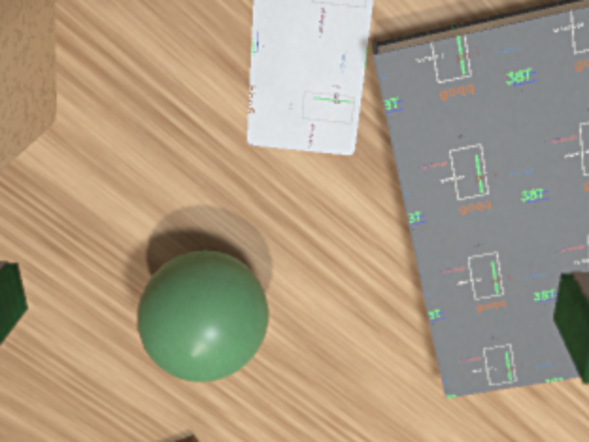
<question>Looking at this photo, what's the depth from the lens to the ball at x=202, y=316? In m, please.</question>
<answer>Approx. 0.322 m.</answer>
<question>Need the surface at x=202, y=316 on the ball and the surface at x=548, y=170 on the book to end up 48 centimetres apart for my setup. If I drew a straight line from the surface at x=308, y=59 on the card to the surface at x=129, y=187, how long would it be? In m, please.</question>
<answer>Approx. 0.117 m.</answer>
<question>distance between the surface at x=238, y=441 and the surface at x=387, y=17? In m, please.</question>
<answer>Approx. 0.281 m.</answer>
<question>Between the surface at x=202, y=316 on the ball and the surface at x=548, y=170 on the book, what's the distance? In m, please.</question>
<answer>Approx. 0.176 m.</answer>
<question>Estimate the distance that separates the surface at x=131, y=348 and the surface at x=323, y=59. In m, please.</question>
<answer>Approx. 0.21 m.</answer>
